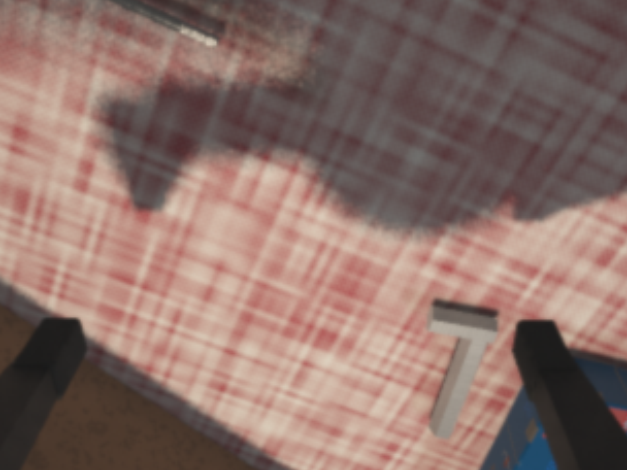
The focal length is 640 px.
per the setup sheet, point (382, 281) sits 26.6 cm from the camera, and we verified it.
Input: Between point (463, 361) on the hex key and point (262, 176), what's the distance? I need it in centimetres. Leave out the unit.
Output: 11.6
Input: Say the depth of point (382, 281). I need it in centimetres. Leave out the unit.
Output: 26.6
